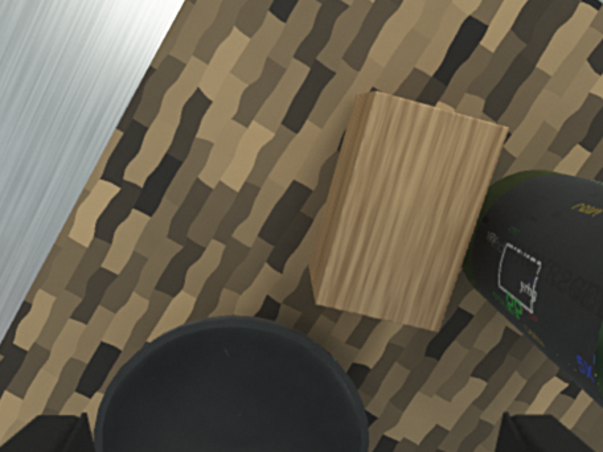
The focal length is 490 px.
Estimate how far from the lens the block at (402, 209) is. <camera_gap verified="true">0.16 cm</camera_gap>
That 0.16 cm doesn't fit this picture. I'd estimate 0.16 metres.
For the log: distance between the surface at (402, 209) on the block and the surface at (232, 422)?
Close to 0.13 metres.
